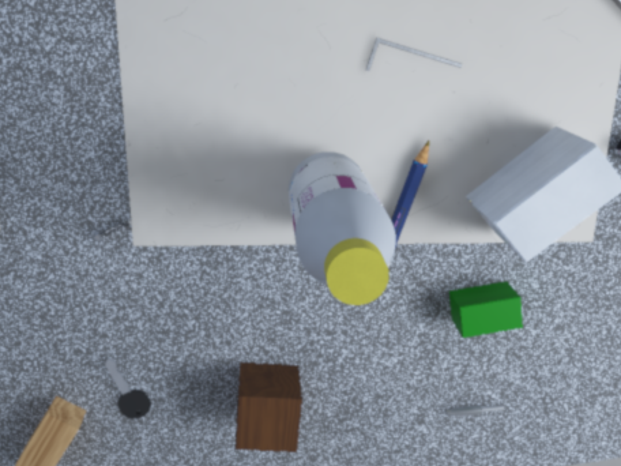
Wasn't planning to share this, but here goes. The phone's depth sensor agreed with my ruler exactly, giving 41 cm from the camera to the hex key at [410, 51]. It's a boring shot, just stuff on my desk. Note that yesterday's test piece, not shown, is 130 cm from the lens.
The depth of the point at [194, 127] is 41.9 cm.
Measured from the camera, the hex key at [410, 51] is 41 cm away.
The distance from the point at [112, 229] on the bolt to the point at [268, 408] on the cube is 16.4 cm.
